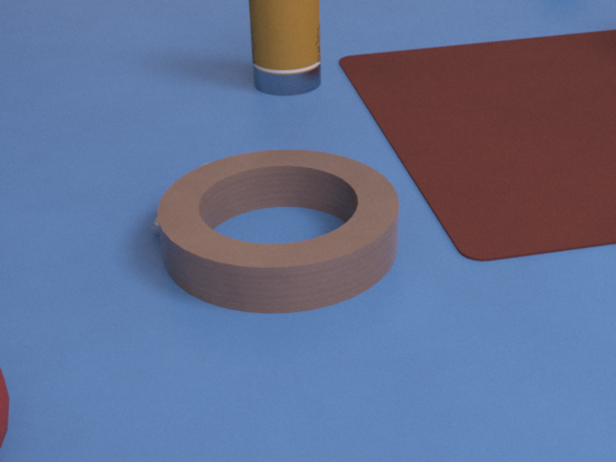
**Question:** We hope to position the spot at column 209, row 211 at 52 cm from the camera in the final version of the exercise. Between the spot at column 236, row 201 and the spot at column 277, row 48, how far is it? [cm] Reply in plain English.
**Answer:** Around 16.1 cm.

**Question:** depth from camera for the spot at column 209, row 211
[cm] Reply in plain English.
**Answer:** I'd estimate 46.2 cm.

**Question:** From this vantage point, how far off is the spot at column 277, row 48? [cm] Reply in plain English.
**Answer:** Its depth is about 60 cm.

